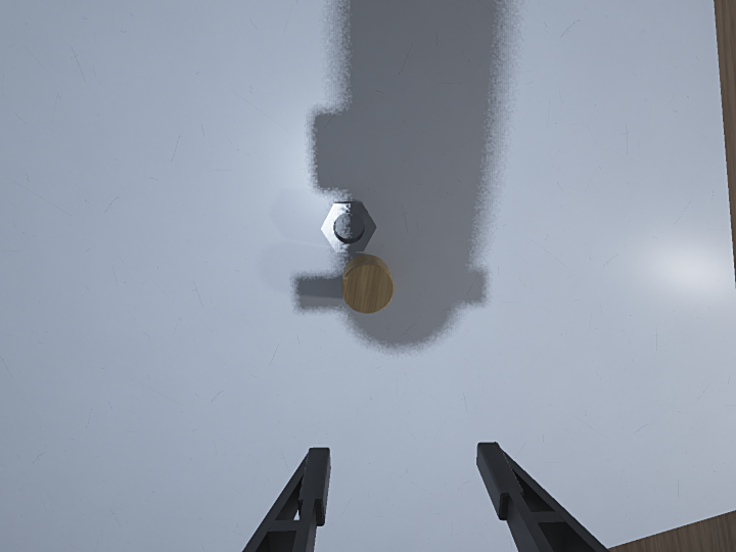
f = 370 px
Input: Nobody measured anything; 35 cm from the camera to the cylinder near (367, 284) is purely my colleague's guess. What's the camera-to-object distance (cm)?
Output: 29.6
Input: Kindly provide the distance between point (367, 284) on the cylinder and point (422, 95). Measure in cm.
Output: 15.4
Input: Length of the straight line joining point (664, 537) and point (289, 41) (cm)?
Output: 184.1
